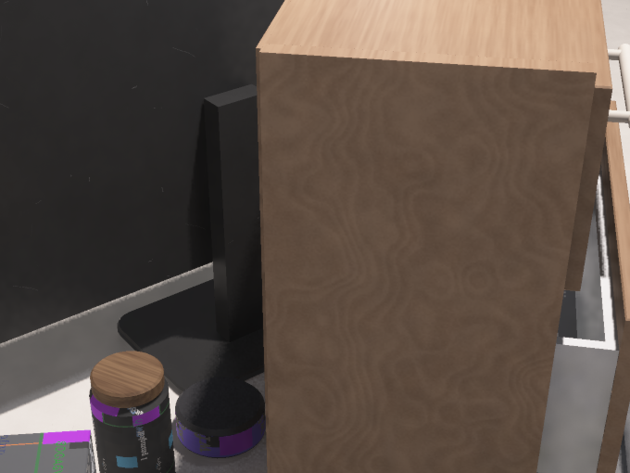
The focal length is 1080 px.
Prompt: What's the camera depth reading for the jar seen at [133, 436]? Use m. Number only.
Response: 0.869

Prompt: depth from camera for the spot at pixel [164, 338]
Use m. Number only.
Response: 1.138

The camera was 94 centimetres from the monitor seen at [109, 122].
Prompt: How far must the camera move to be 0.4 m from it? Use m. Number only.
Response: 0.54

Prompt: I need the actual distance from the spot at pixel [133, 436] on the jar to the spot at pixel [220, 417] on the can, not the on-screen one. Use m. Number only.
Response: 0.134

